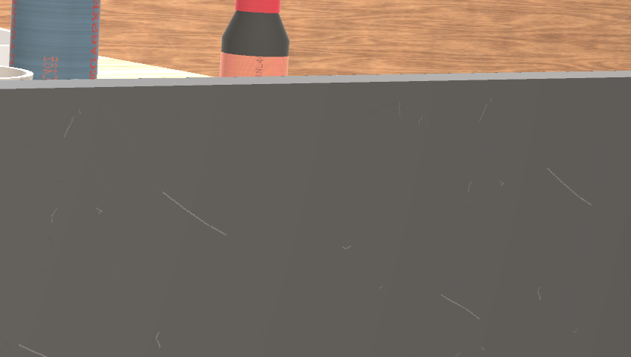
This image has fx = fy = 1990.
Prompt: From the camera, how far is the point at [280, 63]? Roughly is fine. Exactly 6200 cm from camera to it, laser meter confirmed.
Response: It looks closer to 130 cm, so I'd double-check that 6200 cm.

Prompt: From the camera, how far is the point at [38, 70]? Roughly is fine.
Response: 118 cm or so.

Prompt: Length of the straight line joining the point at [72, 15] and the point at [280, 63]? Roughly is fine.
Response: I'd say 17 cm.

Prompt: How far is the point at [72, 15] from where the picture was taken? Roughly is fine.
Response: That's 118 cm.

